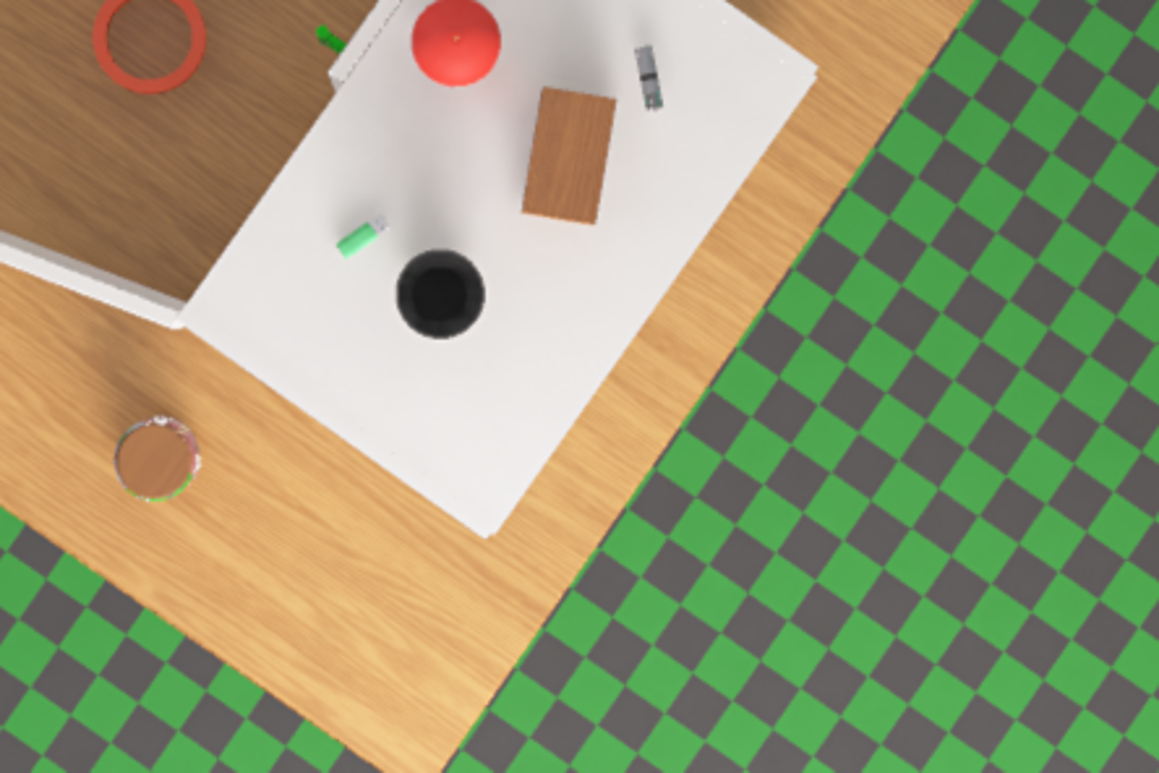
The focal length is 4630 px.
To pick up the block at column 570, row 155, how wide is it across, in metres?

0.05 m or so.

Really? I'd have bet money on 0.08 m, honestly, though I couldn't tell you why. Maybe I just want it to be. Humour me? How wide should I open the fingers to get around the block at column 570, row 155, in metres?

It's about 0.05 m across.

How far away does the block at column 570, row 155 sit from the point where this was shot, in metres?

Close to 3.58 m.

